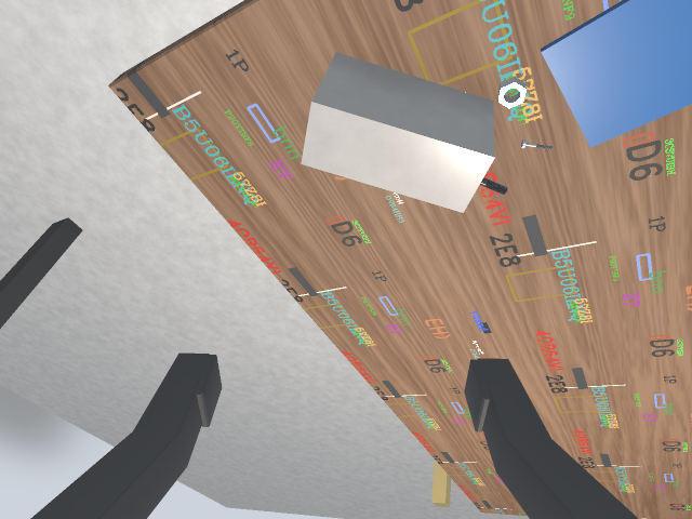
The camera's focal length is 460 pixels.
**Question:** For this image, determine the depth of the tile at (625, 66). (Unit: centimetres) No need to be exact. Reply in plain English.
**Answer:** Maybe 33 centimetres.

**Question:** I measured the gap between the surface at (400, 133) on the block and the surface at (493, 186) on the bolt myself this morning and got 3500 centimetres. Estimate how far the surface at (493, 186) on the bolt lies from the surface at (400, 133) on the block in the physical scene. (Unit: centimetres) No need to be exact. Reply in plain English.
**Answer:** That 3500 centimetres doesn't fit this picture. I'd estimate 14 centimetres.

